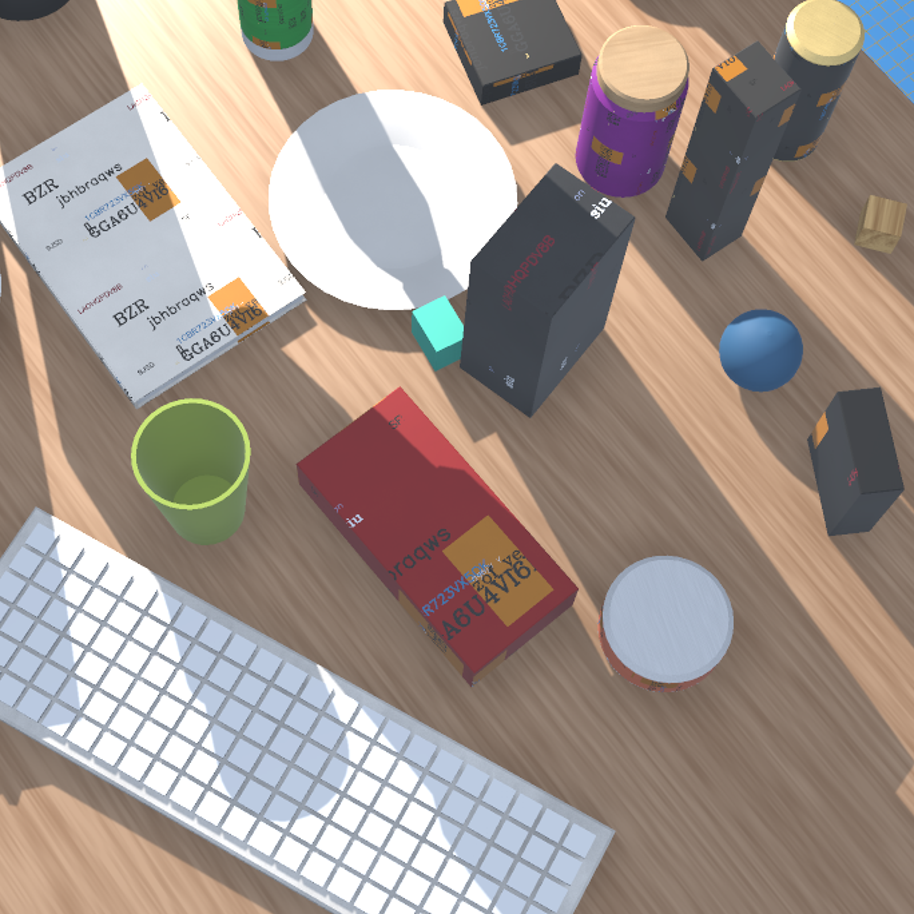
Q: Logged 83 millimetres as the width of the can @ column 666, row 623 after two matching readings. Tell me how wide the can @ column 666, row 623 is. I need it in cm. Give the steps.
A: Real span = 8.3 cm (as stated)
So the width is 8.3 cm.
